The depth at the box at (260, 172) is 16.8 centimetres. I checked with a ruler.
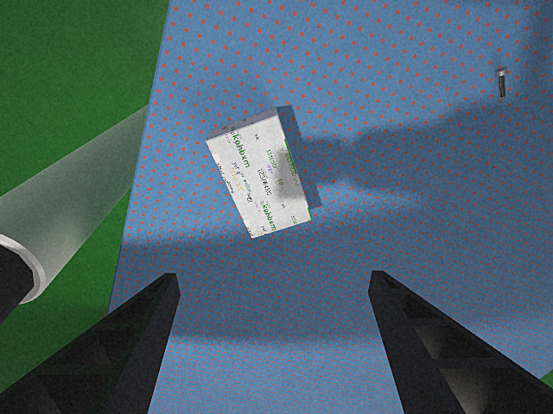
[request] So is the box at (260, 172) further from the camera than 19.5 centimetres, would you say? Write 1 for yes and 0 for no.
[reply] 0
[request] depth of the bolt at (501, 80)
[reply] 16.6 centimetres.
